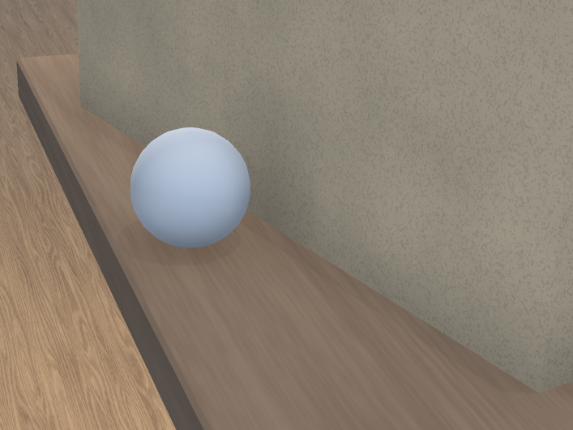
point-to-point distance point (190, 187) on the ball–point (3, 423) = 1187 millimeters
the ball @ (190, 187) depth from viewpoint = 590 millimeters
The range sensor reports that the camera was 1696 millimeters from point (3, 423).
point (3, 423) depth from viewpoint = 1696 millimeters
